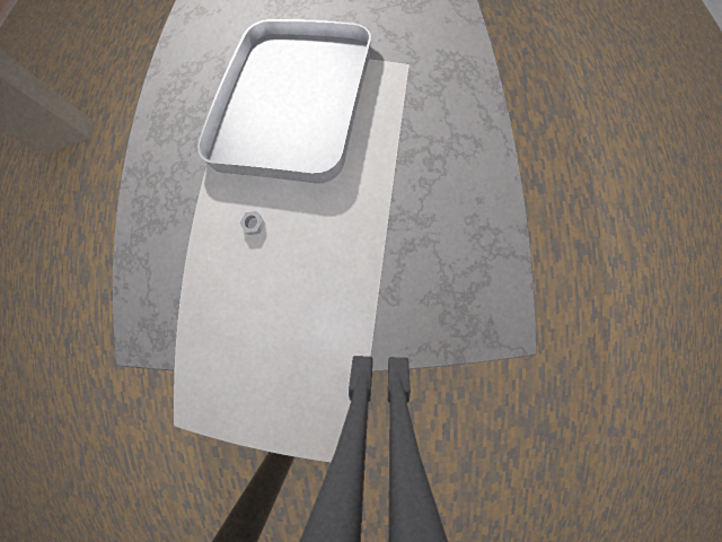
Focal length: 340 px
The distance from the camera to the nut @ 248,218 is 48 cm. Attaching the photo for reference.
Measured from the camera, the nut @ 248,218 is 48 cm away.
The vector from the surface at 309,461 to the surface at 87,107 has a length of 270 cm.
